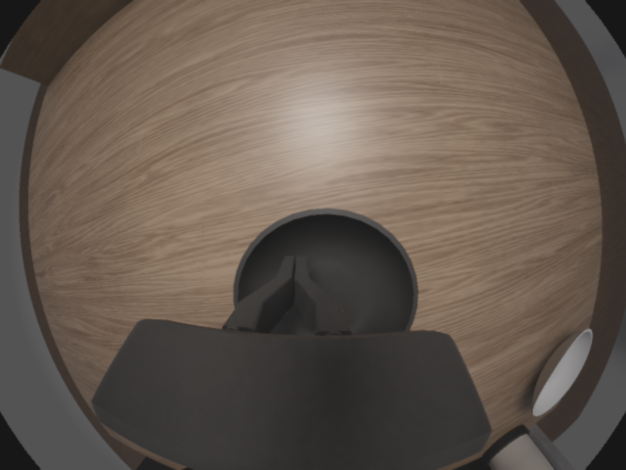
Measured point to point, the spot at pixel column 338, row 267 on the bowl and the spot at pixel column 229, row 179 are 9 centimetres apart.
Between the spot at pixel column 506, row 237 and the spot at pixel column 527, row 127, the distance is 11 centimetres.
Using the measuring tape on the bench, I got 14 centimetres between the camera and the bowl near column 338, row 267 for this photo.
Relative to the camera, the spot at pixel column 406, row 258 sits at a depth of 11 centimetres.
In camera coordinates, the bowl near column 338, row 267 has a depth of 14 centimetres.
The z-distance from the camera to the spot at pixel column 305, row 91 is 14 centimetres.
